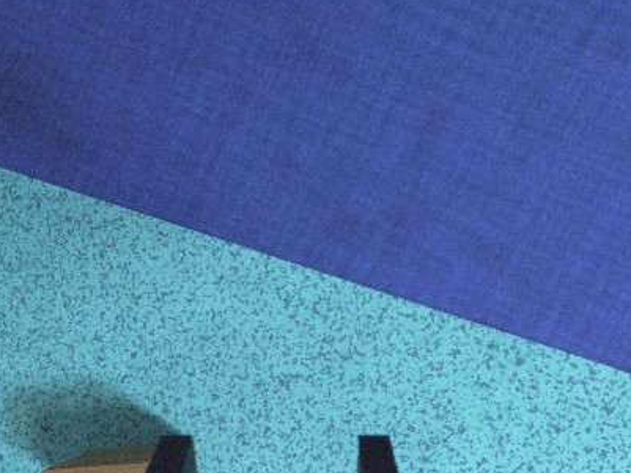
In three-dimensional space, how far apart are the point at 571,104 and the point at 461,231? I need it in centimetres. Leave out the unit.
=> 6.4
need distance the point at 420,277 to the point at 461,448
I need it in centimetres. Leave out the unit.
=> 7
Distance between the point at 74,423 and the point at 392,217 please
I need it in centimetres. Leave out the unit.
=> 17.9
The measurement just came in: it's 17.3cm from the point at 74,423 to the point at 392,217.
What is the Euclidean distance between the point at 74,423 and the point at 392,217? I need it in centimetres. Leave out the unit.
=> 17.3
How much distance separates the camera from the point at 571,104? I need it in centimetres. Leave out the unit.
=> 22.7
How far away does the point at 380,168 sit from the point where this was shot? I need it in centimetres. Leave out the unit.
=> 24.4
